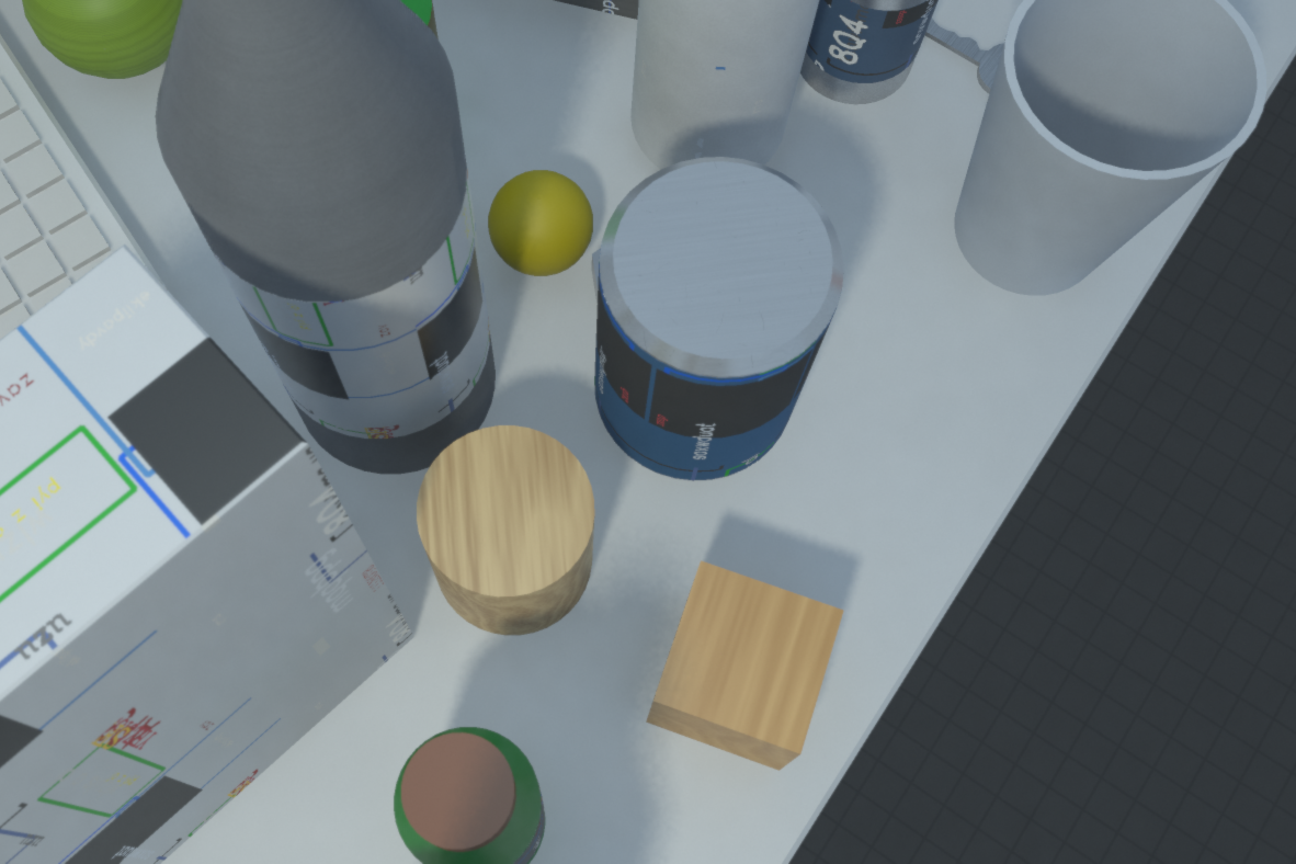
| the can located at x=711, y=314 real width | 71 mm. |
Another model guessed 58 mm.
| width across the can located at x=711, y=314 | 71 mm. |
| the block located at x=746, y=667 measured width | 48 mm. |
